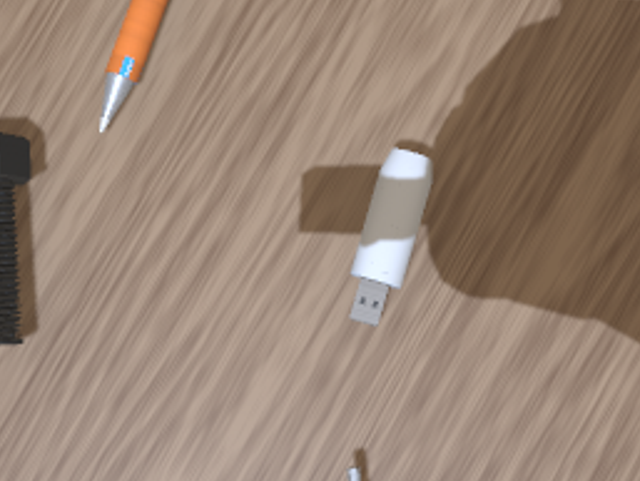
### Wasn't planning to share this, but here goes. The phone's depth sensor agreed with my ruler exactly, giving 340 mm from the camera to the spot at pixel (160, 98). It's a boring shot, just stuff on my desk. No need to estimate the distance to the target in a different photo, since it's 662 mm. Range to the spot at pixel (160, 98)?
The depth is 340 mm.

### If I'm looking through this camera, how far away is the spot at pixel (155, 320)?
The depth is 332 mm.

